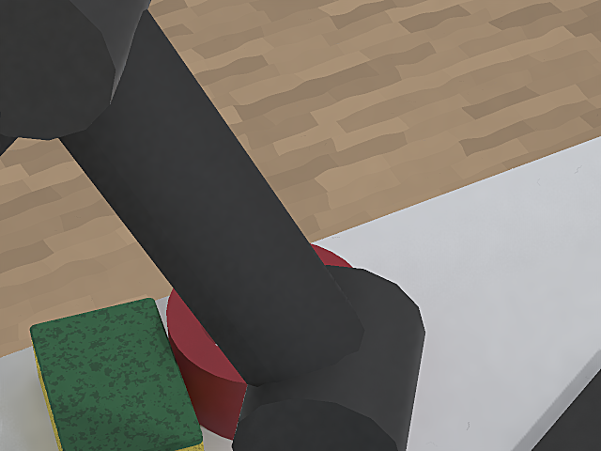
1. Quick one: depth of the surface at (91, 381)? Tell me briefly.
Depth: 918 millimeters.
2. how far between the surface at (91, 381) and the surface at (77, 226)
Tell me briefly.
Estimated: 1268 millimeters.
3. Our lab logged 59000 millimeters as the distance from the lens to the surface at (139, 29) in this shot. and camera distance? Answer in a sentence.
59000 millimeters can't be right. It looks like about 600 millimeters.
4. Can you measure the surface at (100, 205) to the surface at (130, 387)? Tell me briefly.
Estimated: 1301 millimeters.
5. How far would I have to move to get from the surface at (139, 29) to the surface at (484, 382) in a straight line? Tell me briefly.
About 424 millimeters, straight-line.
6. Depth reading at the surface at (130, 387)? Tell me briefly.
914 millimeters or so.
